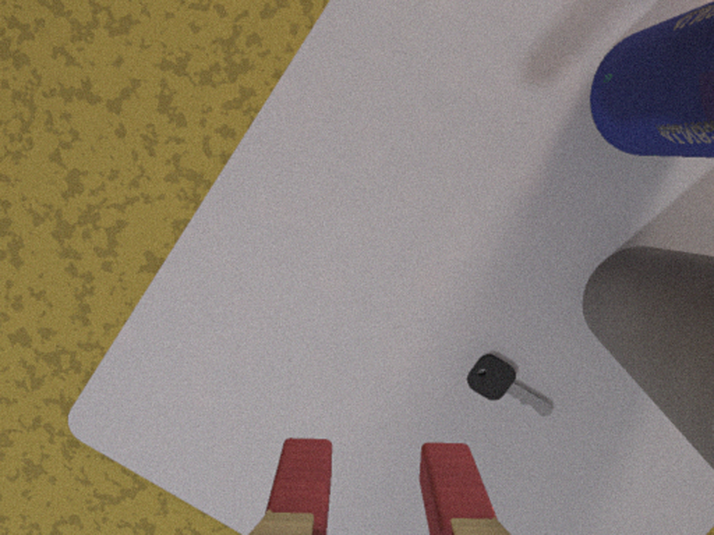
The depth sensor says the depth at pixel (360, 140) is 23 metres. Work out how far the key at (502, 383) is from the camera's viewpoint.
~0.265 metres
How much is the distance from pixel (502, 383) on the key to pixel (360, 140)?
~0.136 metres
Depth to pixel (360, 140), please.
I think there's been a mix-up: it looks like 0.242 metres, not 23 metres.
